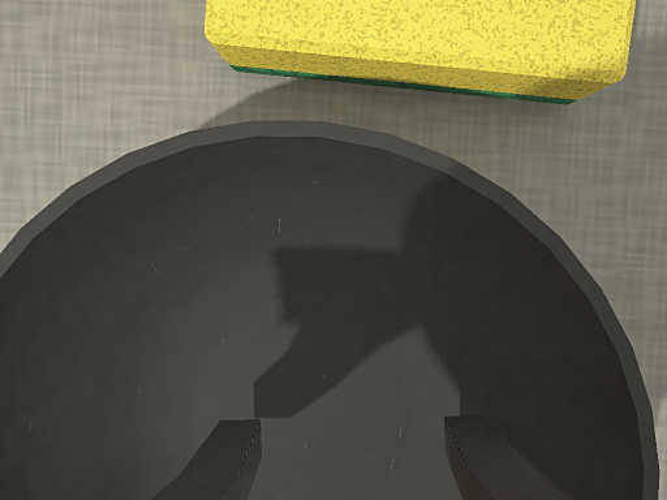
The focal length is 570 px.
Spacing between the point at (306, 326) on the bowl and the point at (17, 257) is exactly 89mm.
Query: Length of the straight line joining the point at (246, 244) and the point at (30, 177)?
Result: 81mm
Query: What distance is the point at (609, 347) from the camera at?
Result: 141mm
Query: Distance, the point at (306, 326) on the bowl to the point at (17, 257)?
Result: 89mm
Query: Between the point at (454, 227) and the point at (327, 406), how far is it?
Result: 77mm
